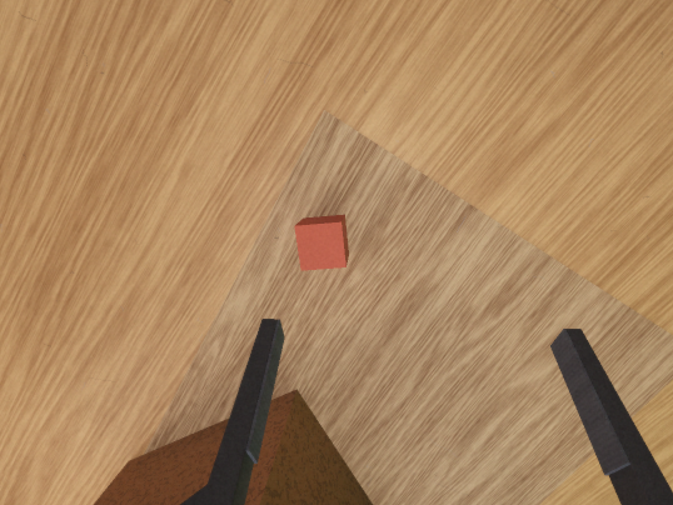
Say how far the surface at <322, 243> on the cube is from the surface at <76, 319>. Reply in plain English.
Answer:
Roughly 188 mm in a straight line.
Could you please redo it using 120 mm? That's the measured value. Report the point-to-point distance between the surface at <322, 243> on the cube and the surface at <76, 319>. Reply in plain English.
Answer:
Straight line: 120 mm.
